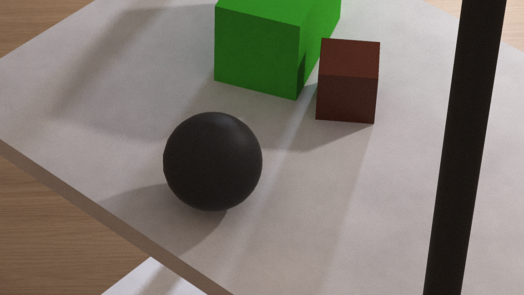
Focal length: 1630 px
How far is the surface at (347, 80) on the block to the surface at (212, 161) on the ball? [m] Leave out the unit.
0.12
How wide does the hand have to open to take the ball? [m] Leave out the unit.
0.056
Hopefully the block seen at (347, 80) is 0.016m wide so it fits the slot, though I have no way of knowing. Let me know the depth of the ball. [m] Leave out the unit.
0.899
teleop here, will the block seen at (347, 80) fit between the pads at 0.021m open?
no
